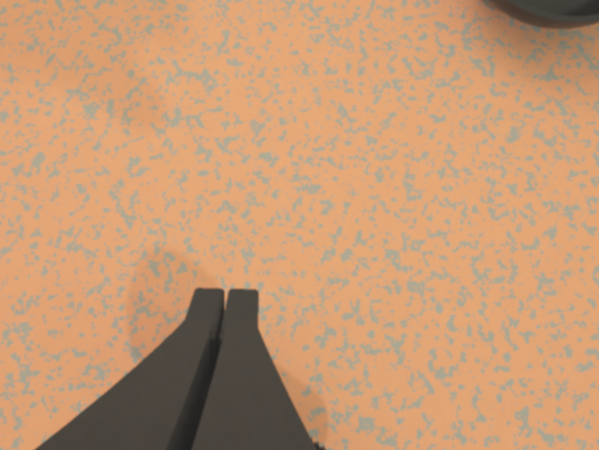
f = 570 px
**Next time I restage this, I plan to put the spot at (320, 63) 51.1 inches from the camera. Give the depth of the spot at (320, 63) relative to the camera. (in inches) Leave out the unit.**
10.1

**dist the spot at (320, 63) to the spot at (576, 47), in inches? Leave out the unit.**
4.5

